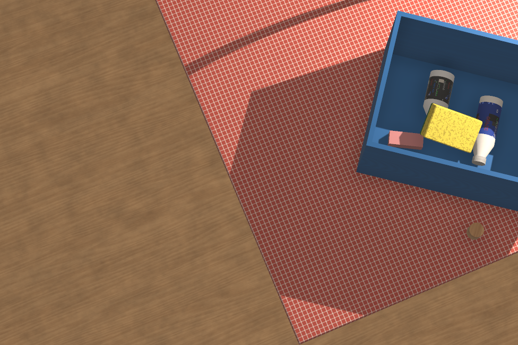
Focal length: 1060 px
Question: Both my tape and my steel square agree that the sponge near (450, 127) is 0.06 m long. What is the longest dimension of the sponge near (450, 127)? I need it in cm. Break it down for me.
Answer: Real size = 6.0 cm (given)
No estimate is needed, so the answer is 6.0 cm.
